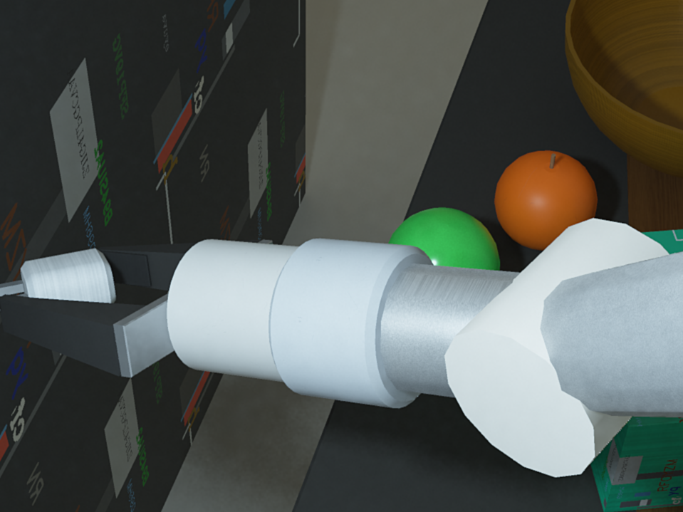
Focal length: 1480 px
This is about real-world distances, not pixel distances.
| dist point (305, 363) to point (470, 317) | 73 mm |
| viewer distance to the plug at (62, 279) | 679 mm |
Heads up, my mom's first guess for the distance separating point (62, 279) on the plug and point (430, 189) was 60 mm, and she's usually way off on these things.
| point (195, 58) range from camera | 1260 mm |
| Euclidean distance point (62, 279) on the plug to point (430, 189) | 321 mm |
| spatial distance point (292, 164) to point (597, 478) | 960 mm |
